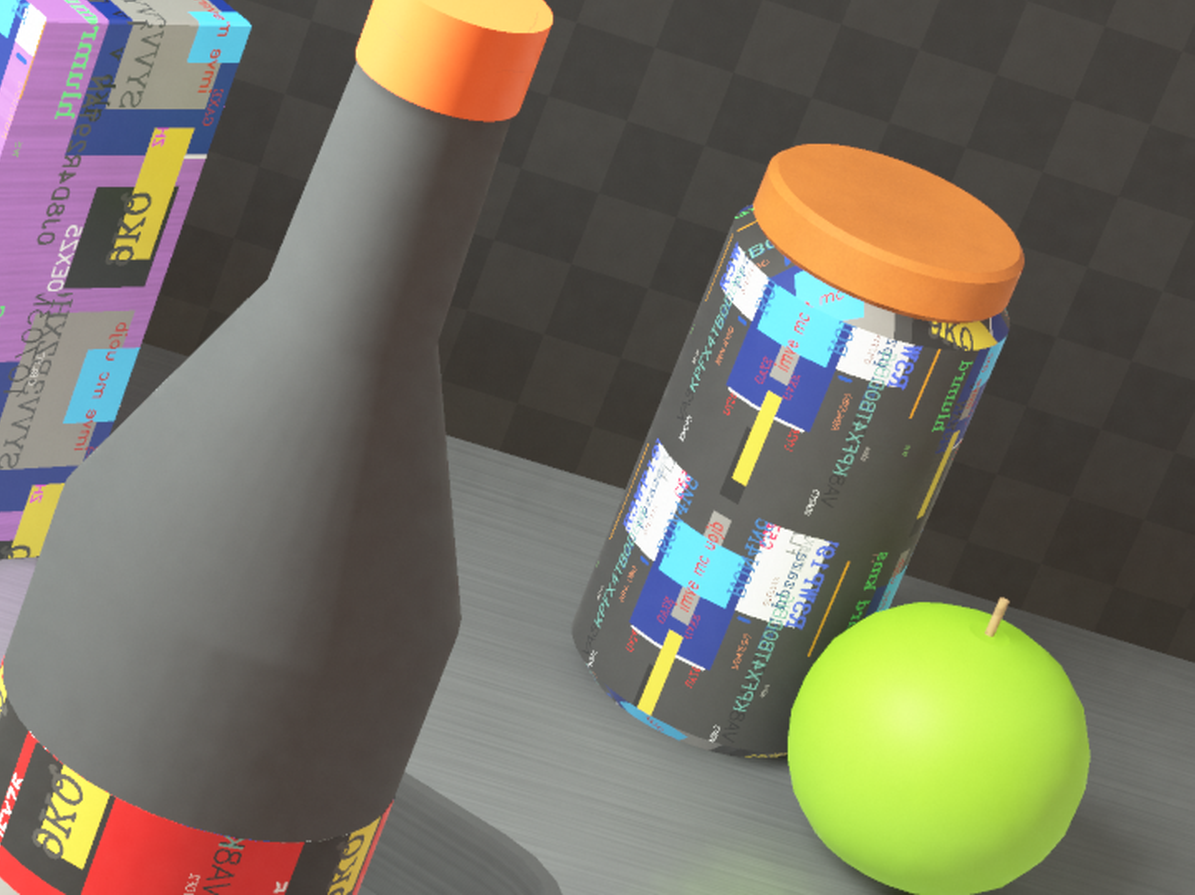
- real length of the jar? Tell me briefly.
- Along its longest axis, the jar measures 162 mm.
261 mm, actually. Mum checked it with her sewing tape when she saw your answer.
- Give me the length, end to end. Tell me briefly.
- The overall length of the jar works out to 261 mm.
